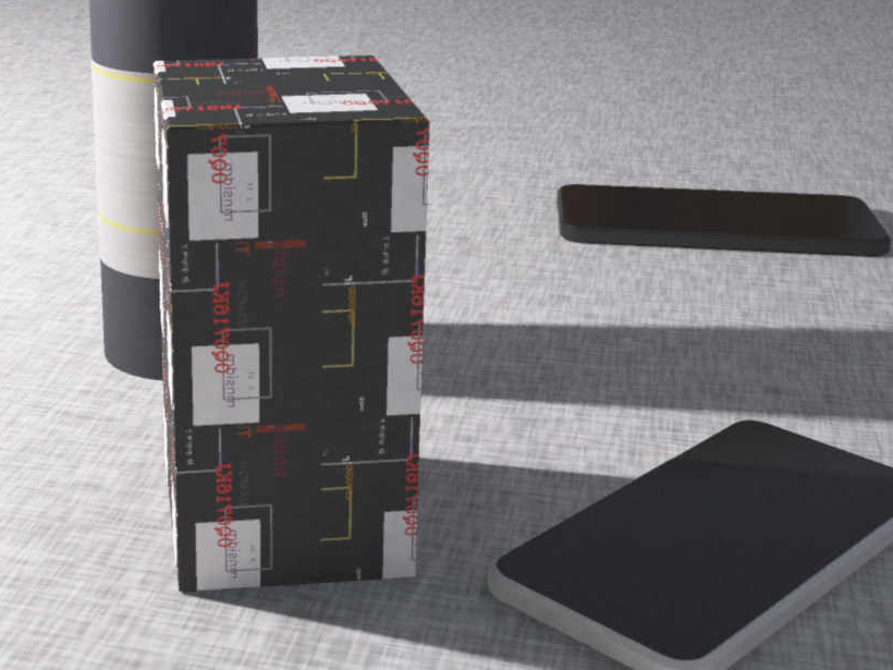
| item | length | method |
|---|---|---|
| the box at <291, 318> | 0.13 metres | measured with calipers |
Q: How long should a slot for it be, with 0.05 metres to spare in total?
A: 0.18 metres
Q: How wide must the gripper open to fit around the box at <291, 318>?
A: about 0.06 metres
